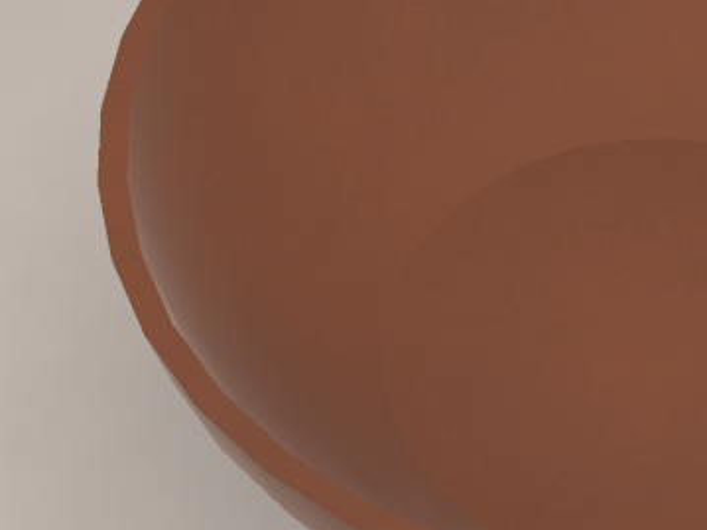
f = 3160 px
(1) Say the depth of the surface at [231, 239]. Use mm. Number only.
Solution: 340
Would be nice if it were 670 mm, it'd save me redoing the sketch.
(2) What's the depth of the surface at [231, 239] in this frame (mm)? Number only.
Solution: 340
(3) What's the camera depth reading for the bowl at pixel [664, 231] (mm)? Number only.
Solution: 360
